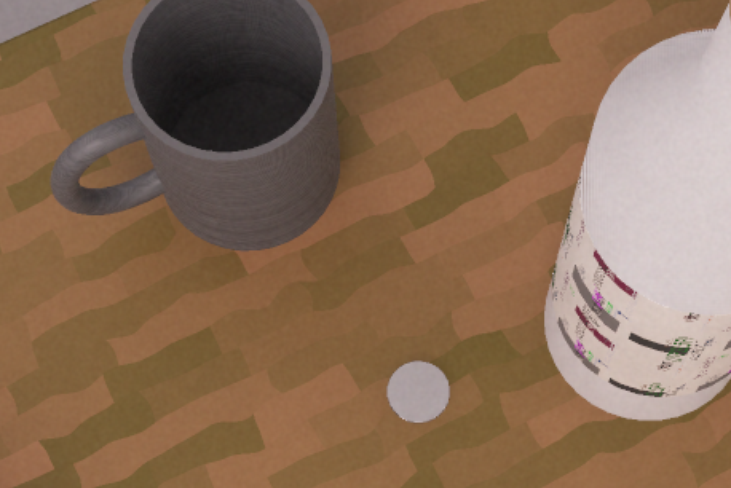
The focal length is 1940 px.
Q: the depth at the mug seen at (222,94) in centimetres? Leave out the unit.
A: 75
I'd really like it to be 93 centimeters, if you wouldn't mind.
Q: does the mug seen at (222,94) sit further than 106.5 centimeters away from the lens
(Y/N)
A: N
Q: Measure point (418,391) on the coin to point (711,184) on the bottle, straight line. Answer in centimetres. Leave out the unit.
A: 23
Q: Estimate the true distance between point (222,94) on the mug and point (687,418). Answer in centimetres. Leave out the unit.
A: 21.6
